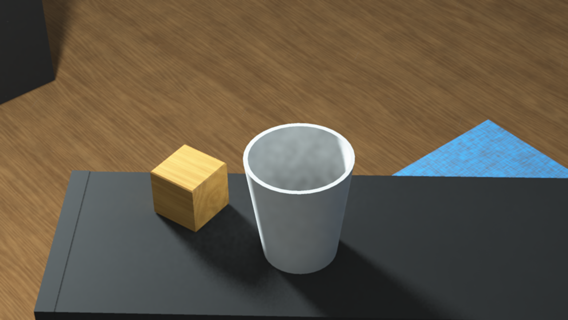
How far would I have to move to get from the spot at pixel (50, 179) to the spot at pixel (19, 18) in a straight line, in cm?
40.8 cm
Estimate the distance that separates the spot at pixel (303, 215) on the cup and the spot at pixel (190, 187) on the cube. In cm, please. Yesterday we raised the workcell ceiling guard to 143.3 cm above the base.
10.5 cm
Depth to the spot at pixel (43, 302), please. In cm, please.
90.1 cm
